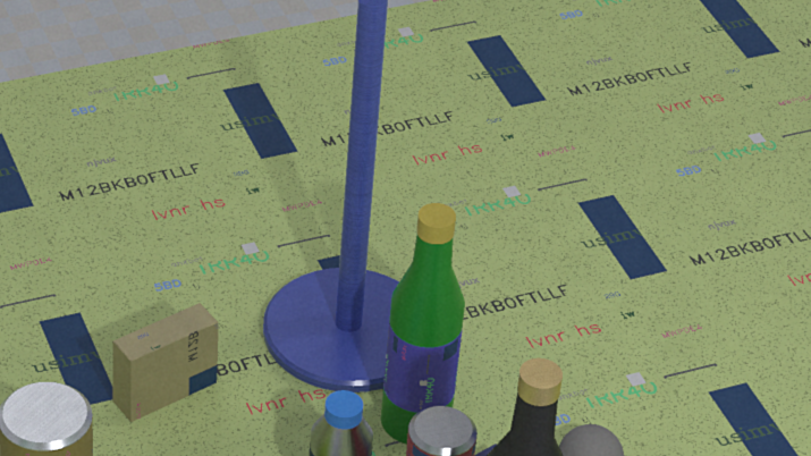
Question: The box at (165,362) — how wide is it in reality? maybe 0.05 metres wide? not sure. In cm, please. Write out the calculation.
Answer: Depth ≈ 207.1 cm
Edge pixels: (113, 385), (217, 339)
Size in the image = √((217 − 113)² + (385 − 339)²) = 114 px
Focal length ≈ 2460 px
Actual size = depth × size in the image ÷ focal length = 207.1 × 114 ÷ 2460 = 9.6 cm
